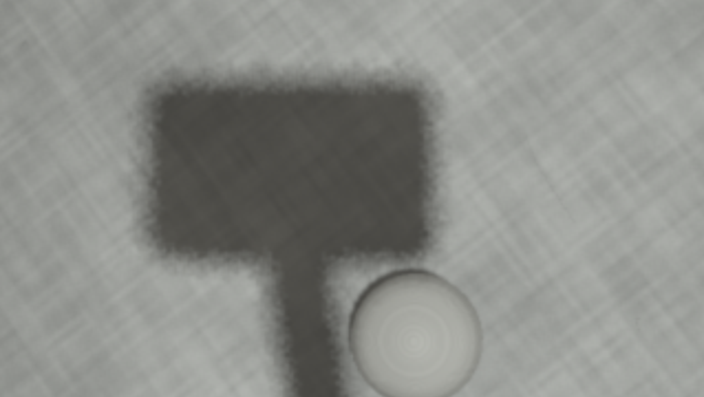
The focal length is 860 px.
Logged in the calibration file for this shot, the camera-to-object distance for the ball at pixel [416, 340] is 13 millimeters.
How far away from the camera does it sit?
It looks closer to 257 millimeters, so I'd double-check that 13 millimeters.
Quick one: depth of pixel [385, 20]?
316 millimeters
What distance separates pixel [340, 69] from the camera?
315 millimeters
